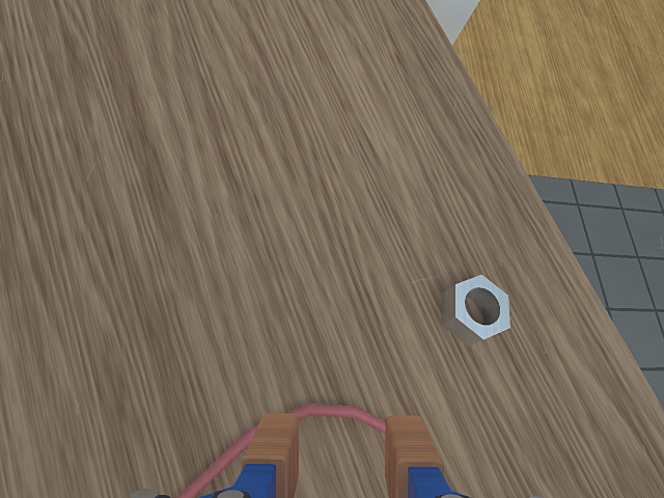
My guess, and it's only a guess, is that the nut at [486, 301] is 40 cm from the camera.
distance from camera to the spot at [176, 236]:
19.9 cm
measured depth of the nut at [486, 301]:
21.7 cm
